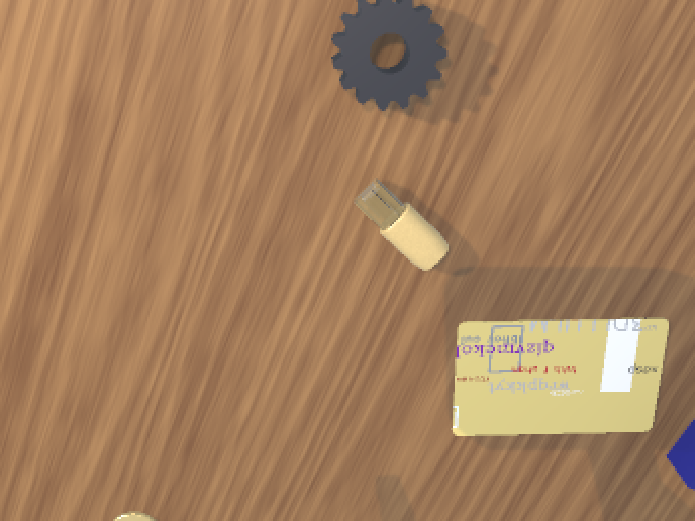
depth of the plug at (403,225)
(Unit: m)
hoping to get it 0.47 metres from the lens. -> 0.283
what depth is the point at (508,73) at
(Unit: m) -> 0.276
